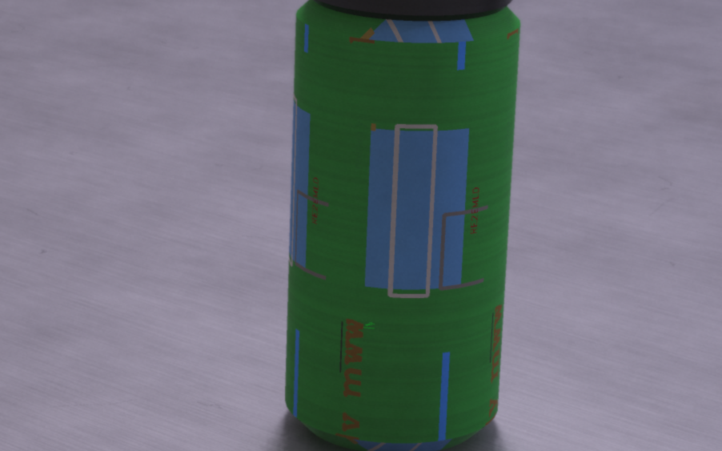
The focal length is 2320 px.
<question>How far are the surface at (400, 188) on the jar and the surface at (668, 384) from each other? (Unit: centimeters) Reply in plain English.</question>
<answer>Somewhere around 14 cm.</answer>
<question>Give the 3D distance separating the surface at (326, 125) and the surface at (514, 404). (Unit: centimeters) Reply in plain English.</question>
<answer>About 12.1 cm.</answer>
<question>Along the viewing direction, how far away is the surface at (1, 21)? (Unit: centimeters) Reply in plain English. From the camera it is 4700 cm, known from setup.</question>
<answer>It looks closer to 119.7 cm, so I'd double-check that 4700 cm.</answer>
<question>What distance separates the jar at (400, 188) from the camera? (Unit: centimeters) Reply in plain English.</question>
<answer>That's 64.4 cm.</answer>
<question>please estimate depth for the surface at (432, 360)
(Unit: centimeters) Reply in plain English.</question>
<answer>I'd say 66.1 cm.</answer>
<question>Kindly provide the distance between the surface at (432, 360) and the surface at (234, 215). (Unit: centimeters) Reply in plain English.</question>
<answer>My estimate is 24.4 cm.</answer>
